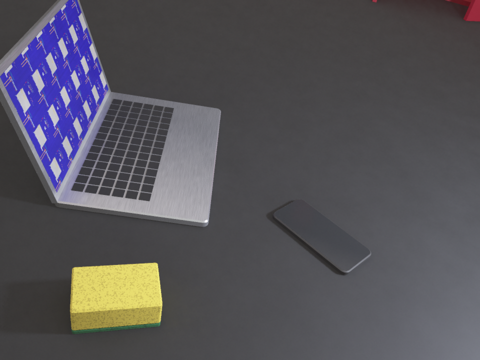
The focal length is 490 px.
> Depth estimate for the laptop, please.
Roughly 82.6 centimeters
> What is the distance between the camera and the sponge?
Roughly 53.8 centimeters
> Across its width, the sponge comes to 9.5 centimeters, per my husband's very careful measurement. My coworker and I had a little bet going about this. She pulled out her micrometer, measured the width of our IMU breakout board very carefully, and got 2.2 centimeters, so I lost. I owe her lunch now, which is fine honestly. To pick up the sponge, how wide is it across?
9.5 centimeters
